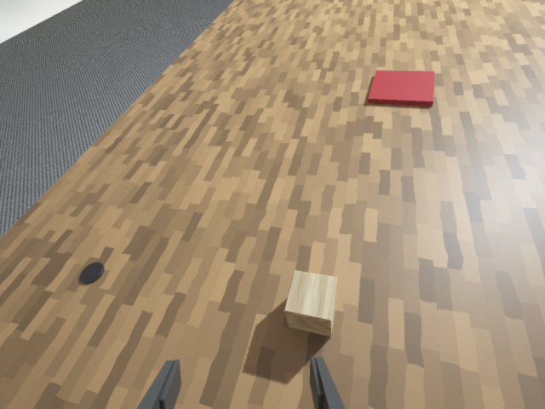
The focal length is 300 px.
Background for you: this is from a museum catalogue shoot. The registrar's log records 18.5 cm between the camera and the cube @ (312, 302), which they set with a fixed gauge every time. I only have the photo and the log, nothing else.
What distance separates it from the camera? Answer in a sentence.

That's 18.5 cm.

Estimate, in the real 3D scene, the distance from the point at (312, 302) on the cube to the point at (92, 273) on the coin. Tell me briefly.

Straight line: 19.5 cm.

